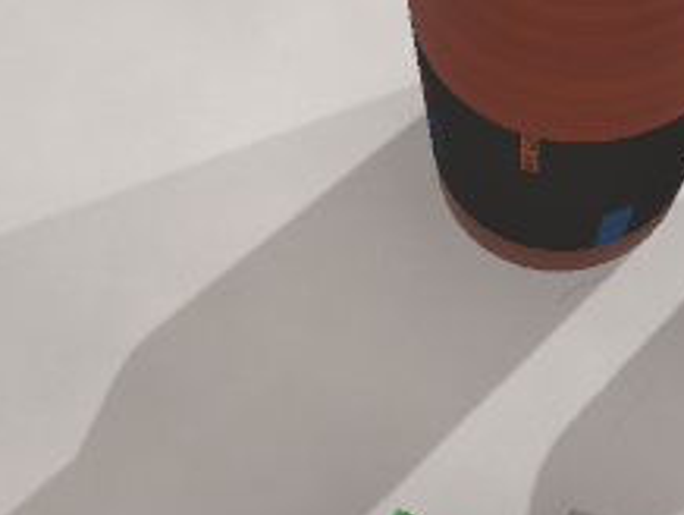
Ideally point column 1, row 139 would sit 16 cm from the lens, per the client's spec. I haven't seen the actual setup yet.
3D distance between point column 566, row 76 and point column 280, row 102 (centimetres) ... 10.4
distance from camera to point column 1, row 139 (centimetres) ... 23.4
